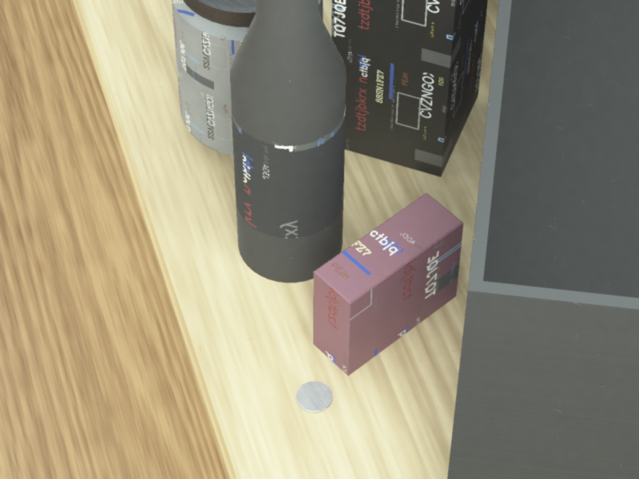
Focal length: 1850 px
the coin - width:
1.9 centimetres
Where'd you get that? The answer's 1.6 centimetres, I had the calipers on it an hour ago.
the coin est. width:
1.6 centimetres
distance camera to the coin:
82.3 centimetres
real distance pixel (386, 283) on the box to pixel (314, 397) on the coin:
6.3 centimetres
